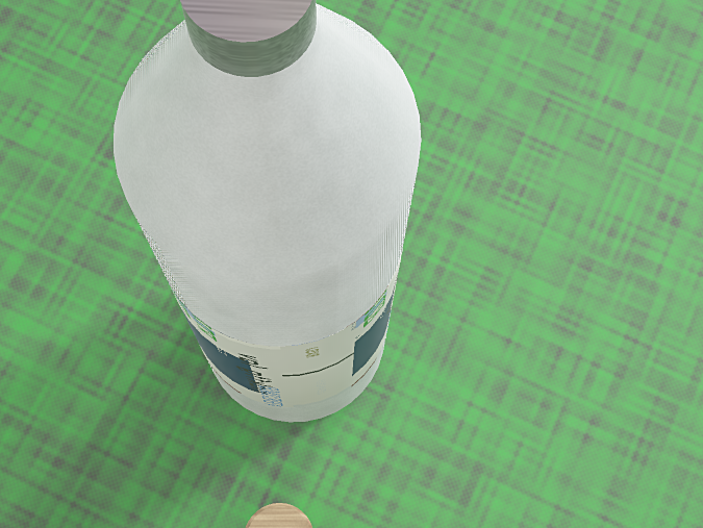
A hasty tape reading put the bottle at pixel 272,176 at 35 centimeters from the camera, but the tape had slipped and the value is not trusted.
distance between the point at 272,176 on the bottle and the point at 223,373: 20.3 centimeters
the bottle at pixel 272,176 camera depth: 27 centimeters
